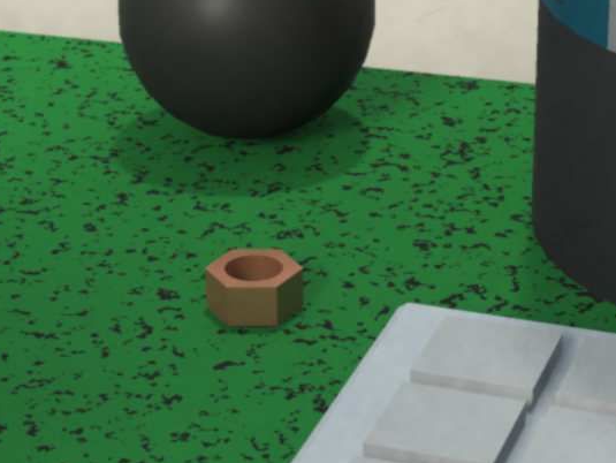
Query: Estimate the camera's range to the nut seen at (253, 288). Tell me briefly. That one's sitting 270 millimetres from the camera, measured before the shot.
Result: It's 270 millimetres, as stated.
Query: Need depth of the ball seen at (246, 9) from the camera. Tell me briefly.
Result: Depth: 303 millimetres.
